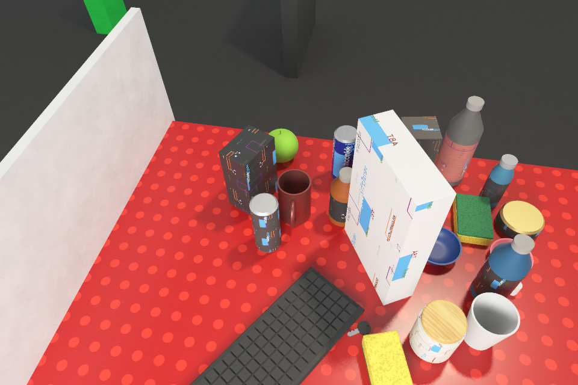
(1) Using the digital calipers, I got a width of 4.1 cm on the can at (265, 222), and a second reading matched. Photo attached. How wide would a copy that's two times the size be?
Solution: 8.2 cm
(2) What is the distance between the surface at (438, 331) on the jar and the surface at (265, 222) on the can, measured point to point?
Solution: 27.6 cm
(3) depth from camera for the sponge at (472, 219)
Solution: 71.3 cm
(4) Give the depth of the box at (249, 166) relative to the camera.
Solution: 67 cm
